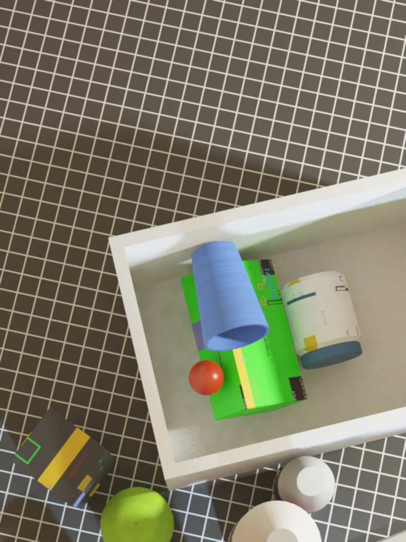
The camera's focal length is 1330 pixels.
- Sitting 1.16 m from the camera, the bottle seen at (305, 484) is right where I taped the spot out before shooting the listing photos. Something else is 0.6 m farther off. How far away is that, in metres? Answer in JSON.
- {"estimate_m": 1.76}
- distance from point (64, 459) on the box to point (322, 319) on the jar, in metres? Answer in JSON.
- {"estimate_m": 0.29}
